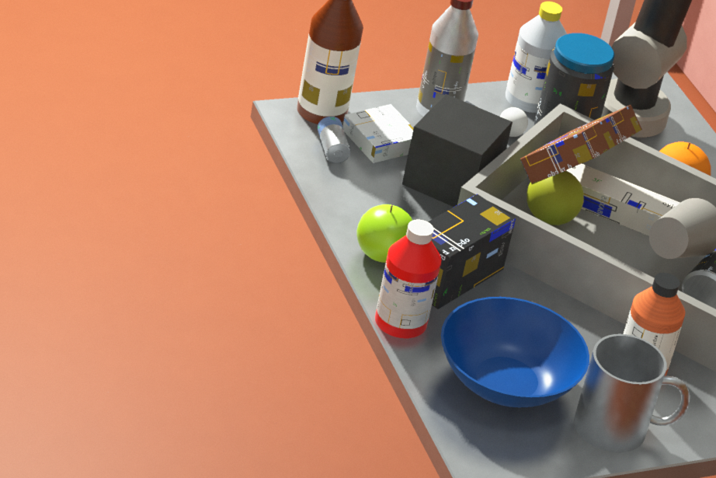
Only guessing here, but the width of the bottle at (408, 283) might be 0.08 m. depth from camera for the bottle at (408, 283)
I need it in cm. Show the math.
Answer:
Real size: about 6.2 cm
Edge pixels: (384, 273), (436, 284)
Apparent size = sqrt((436 - 384)^2 + (284 - 273)^2) = 53 px
Focal length: about 2160 px
Depth = focal length * real size / apparent size = 2160 * 6.2 / 53 = 252.7 cm
